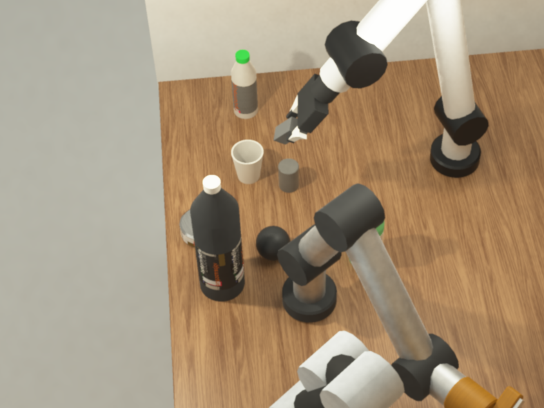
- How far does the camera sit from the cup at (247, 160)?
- 7.8 feet
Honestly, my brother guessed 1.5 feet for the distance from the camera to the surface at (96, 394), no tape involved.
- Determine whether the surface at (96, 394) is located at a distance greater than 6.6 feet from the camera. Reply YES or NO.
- YES
